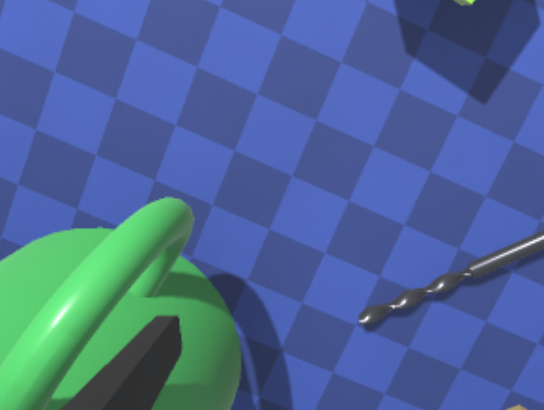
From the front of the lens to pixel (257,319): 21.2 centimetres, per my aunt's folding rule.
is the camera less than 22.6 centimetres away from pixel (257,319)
Yes
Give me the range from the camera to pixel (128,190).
20.7 centimetres
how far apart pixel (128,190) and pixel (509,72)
12.3 centimetres
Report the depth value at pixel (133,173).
20.5 centimetres
